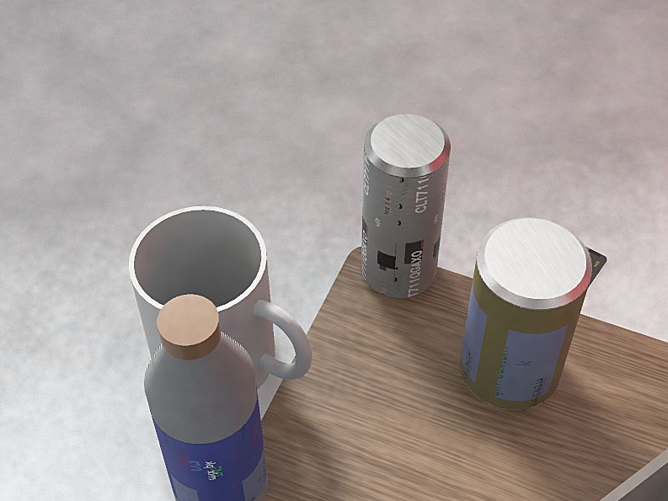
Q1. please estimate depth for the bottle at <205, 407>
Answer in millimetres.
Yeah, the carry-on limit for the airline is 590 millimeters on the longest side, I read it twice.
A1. 550

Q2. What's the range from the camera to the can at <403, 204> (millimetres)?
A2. 671

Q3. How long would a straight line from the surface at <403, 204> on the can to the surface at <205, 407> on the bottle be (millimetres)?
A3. 195

